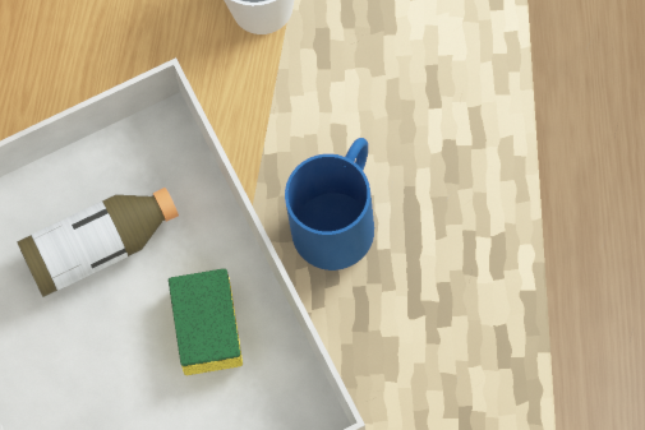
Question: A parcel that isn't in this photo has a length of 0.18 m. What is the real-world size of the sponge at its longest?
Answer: ~0.09 m

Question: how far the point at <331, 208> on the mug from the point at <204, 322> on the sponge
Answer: ~0.17 m

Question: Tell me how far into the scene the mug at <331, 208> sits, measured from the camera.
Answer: ~3.01 m

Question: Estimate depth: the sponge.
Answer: ~2.94 m

